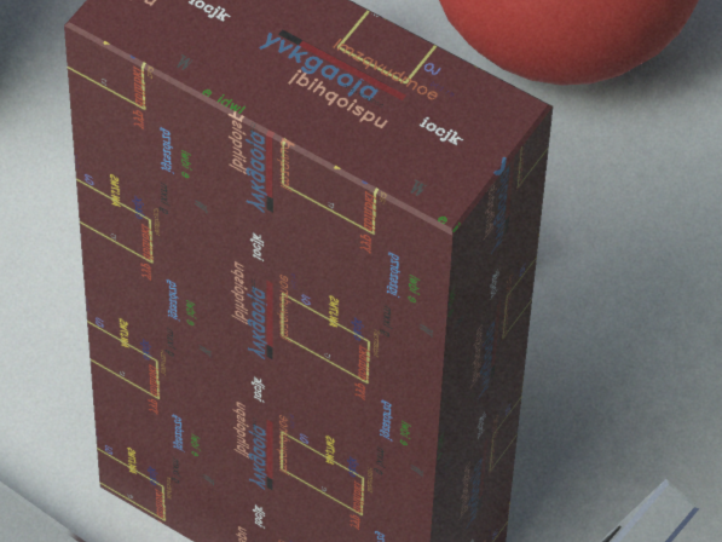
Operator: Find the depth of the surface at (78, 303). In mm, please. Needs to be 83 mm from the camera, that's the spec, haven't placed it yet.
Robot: 892
